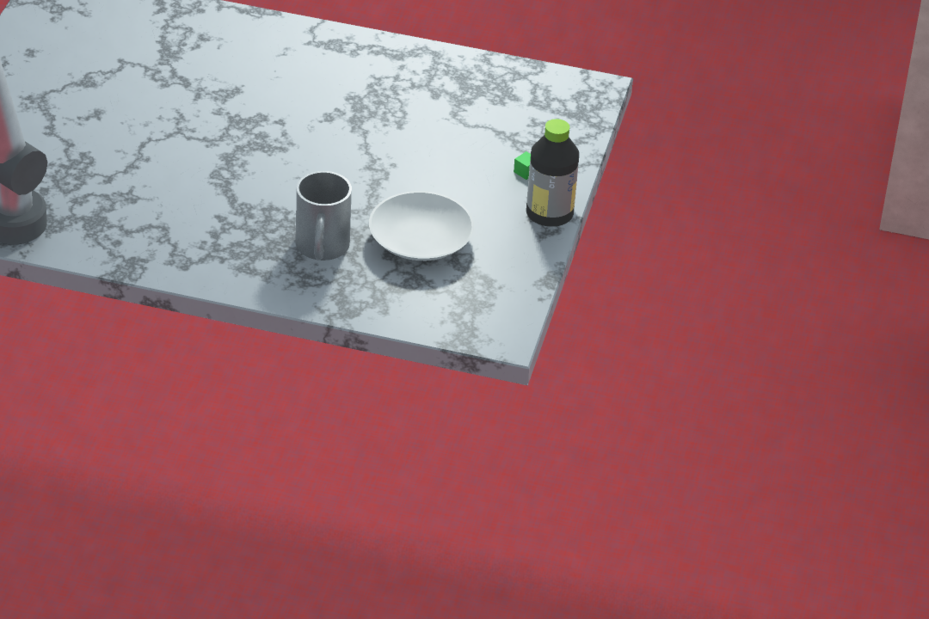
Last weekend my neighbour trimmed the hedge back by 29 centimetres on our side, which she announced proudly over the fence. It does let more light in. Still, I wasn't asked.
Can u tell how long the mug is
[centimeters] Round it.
11 centimetres.
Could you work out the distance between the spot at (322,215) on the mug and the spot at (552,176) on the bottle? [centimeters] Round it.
29 centimetres.
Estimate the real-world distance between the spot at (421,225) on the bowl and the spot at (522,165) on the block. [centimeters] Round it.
17 centimetres.
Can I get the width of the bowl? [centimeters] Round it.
13 centimetres.
